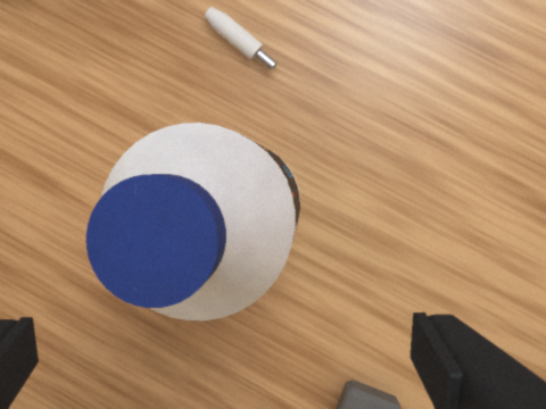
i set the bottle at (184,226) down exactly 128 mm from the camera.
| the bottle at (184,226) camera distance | 128 mm. |
